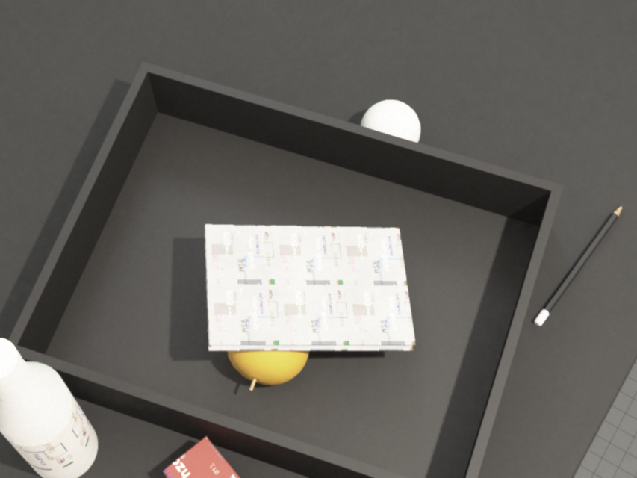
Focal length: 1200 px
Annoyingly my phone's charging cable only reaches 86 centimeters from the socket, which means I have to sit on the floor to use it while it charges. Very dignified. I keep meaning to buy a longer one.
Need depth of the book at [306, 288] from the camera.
101.8 centimeters

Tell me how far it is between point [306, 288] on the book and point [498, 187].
20.2 centimeters

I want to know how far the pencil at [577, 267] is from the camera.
109.8 centimeters

